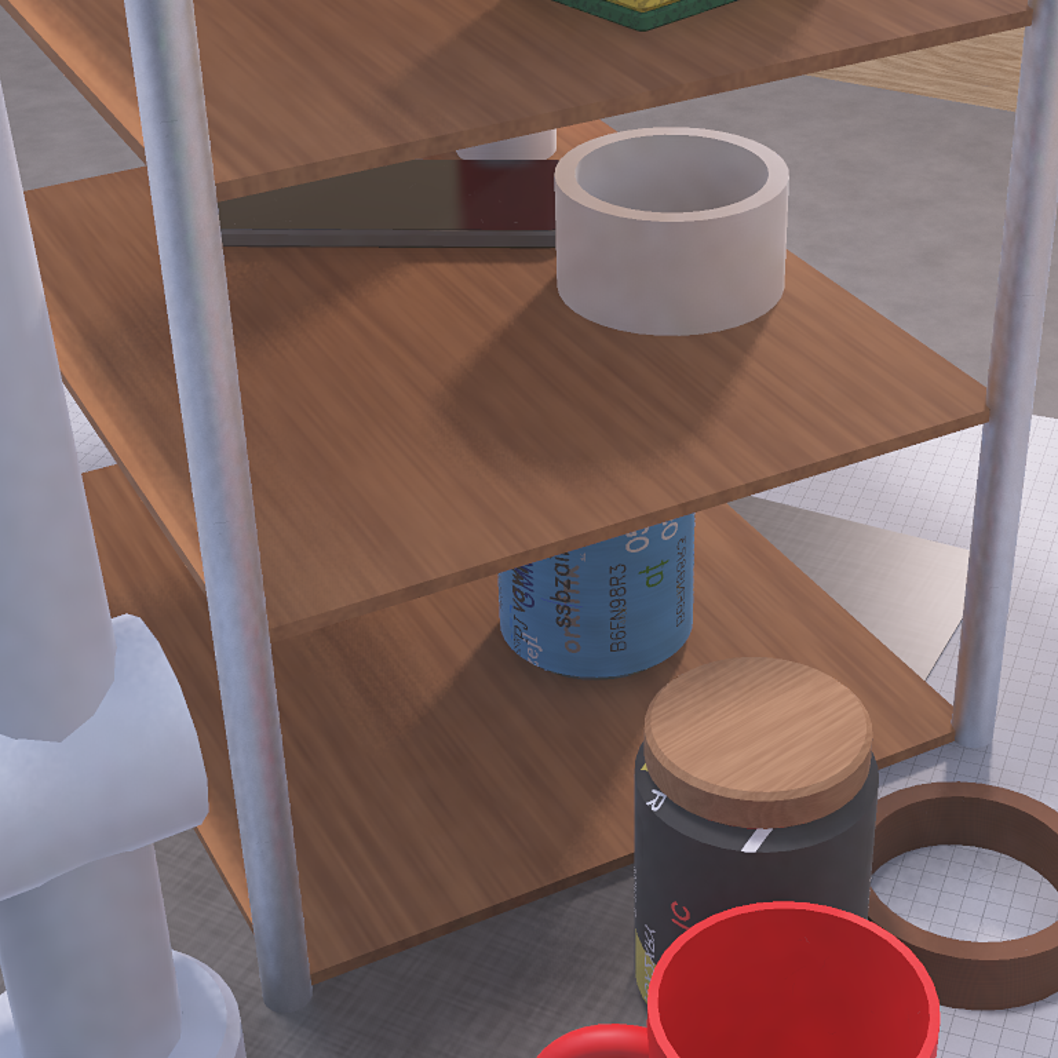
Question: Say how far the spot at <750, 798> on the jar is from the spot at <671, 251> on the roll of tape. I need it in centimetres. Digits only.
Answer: 23.8

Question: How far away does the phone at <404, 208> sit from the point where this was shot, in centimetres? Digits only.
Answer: 88

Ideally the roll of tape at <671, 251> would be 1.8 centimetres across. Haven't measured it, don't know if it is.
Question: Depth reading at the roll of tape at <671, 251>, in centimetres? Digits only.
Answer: 77.8

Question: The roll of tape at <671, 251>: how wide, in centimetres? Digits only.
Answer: 8.9

